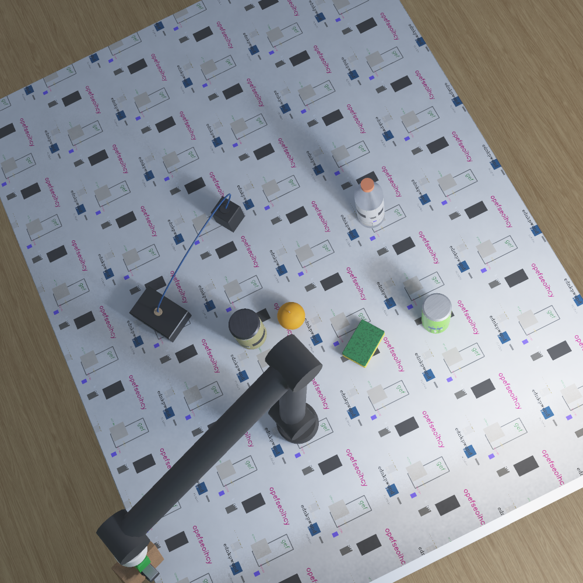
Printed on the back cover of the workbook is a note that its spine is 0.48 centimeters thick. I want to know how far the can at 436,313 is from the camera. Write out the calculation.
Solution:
Actual size ≈ 6.4 cm
Edges: (421, 313), (450, 313)
Apparent size = 450 - 421 = 29 px
Focal length ≈ 920 px
Distance = focal length · actual size / apparent size = 920 · 6.4 / 29 = 203.0 cm
